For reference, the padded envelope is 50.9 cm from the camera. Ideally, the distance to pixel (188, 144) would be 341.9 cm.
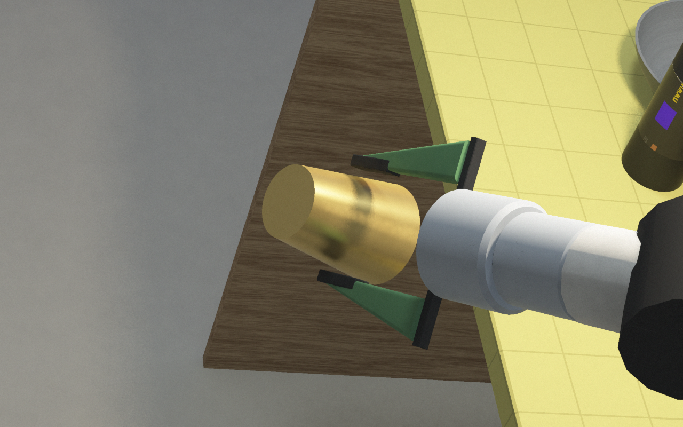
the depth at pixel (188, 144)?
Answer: 255.7 cm.
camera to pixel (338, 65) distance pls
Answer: 184.1 cm.
